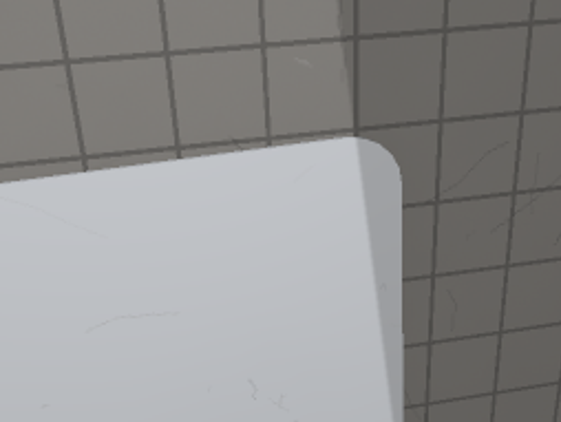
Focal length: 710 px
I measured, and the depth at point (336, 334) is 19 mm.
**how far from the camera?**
I think there's been a mix-up: it looks like 18.8 cm, not 19 mm.

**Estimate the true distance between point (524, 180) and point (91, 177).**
about 10.8 cm

